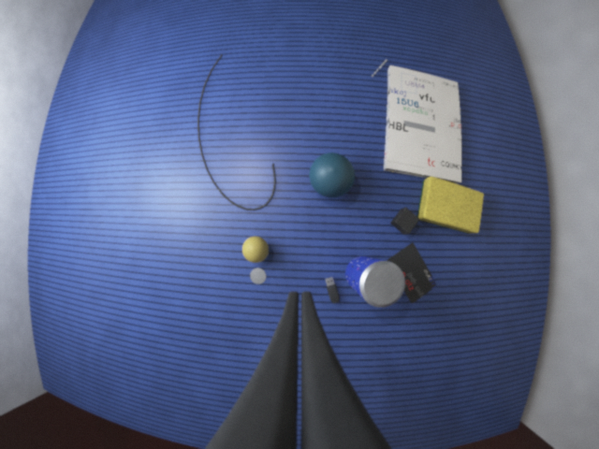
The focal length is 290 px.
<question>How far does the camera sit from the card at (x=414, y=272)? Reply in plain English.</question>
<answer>The depth of the card at (x=414, y=272) is 16.9 inches.</answer>
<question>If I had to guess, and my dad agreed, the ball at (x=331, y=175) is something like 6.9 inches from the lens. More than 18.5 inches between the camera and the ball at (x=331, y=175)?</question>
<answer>No.</answer>
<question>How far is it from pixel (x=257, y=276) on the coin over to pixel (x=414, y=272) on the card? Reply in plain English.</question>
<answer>From pixel (x=257, y=276) on the coin to pixel (x=414, y=272) on the card it is 9.8 inches.</answer>
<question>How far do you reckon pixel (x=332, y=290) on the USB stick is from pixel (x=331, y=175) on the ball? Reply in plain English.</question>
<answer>The segment joining pixel (x=332, y=290) on the USB stick and pixel (x=331, y=175) on the ball has a length of 6.8 inches.</answer>
